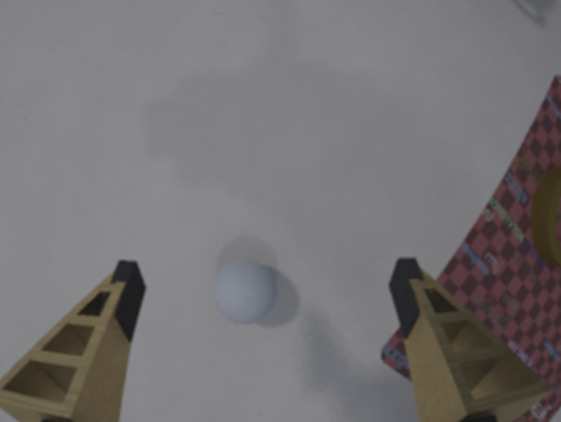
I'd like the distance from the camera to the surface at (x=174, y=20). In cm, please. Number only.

22.8

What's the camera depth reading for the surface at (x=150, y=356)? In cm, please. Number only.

24.3

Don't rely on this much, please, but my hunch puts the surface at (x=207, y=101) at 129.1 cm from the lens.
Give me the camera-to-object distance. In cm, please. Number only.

23.6

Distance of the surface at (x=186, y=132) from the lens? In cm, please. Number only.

23.5

